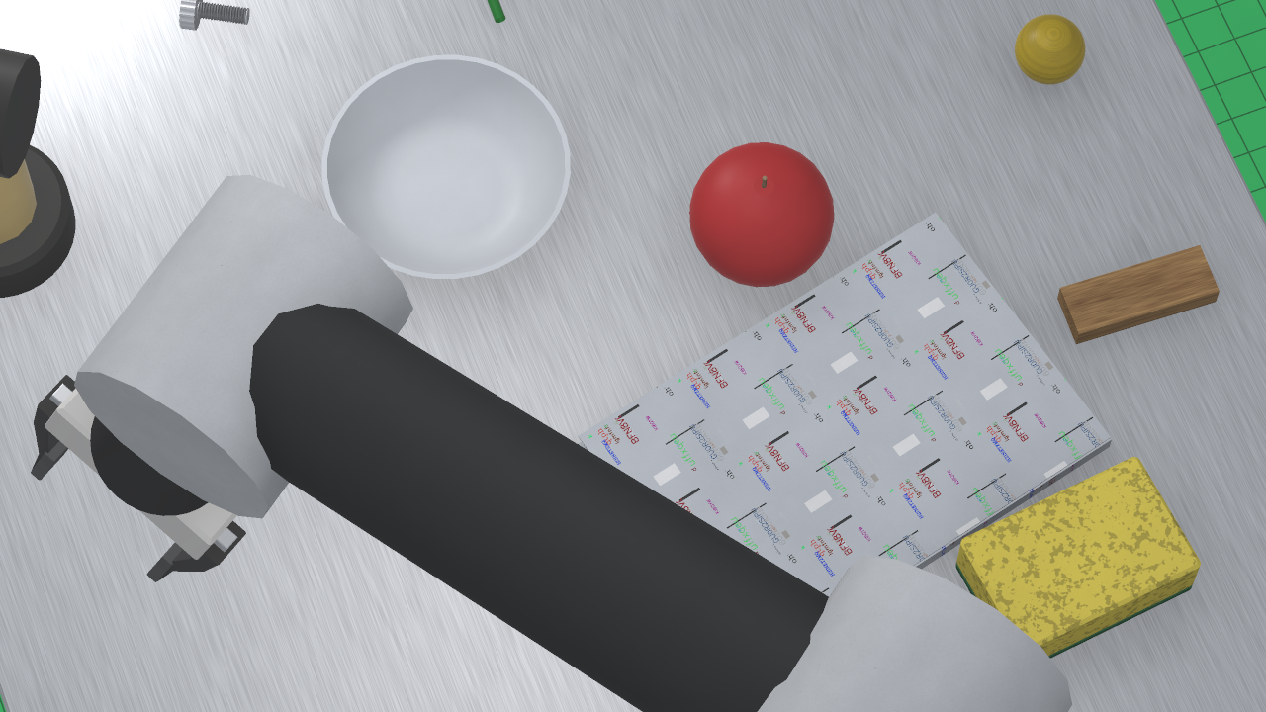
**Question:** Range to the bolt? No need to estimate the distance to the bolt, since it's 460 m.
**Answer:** That 460 m doesn't fit this picture. I'd estimate 2.26 m.

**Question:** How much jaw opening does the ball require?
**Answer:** I'd estimate 0.04 m.

